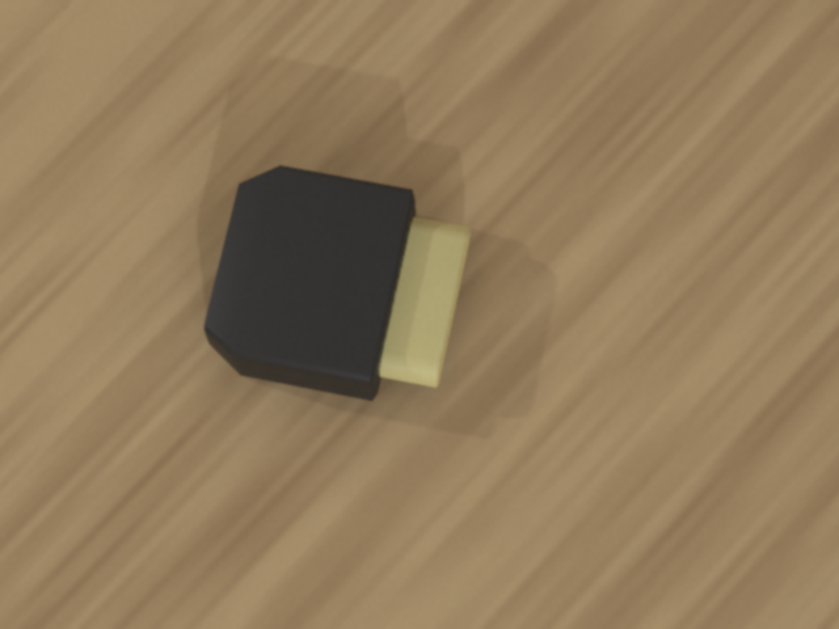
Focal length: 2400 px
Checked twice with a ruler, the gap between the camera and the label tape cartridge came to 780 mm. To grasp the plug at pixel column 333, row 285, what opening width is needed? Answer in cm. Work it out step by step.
Distance ≈ 38.1 cm
Endpoints: (219, 261), (454, 308)
Size in pixels = sqrt((454 - 219)^2 + (308 - 261)^2) = 240 px
Actual size = distance * size in pixels / focal length = 38.1 * 240 / 2400 = 3.8 cm
